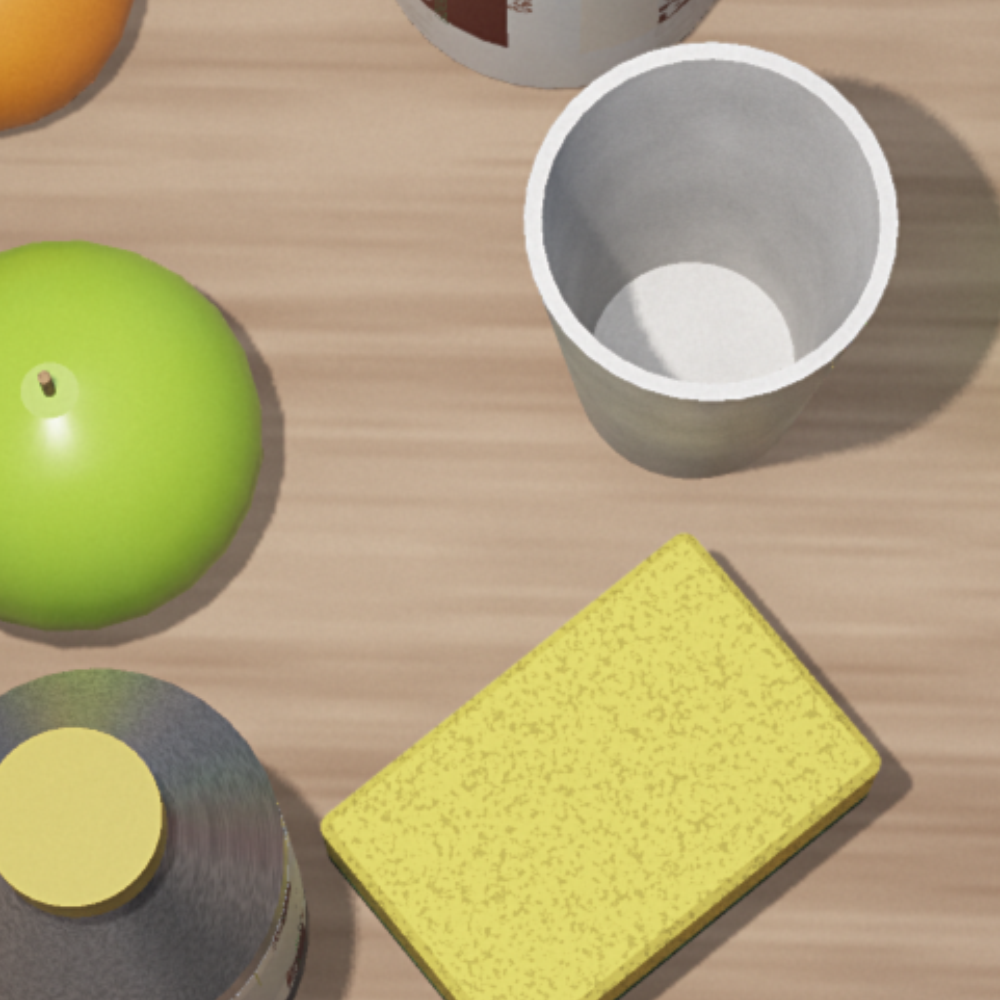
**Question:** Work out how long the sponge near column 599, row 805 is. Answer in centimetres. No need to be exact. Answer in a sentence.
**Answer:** I'd say 9 centimetres.

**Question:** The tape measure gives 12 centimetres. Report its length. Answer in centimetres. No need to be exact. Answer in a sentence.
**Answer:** It's 12 centimetres, as stated.

